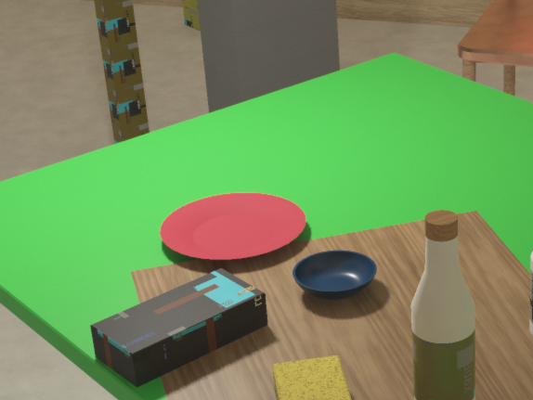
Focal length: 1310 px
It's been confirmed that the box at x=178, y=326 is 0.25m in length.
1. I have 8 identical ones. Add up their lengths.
That comes to 2m.
